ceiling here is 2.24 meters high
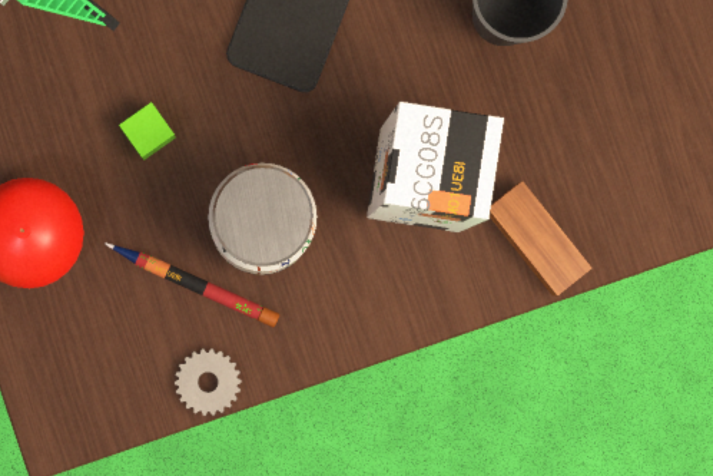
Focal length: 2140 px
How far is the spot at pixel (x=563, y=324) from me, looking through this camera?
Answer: The spot at pixel (x=563, y=324) sits about 2.29 meters away.
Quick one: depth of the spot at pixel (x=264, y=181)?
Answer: 1.52 meters.
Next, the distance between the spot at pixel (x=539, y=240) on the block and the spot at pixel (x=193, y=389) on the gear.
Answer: roughly 0.29 meters
